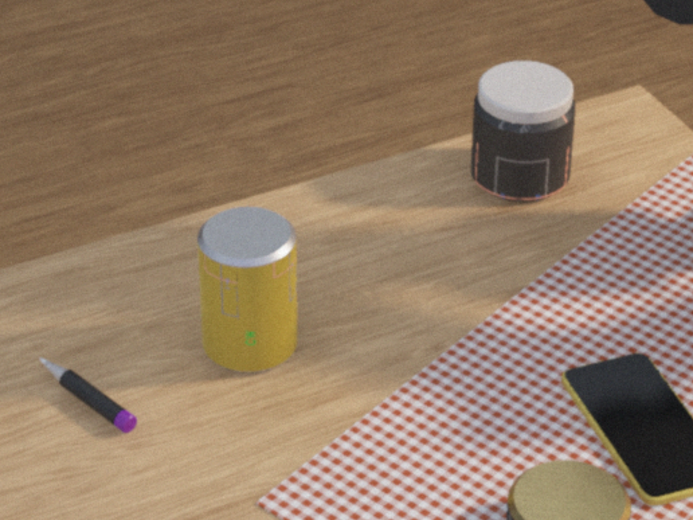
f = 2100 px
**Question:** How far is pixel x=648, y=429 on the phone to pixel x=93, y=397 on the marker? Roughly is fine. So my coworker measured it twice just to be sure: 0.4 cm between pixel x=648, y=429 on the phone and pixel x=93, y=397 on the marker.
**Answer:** I think there's been a mix-up: it looks like 0.4 m, not 0.4 cm.

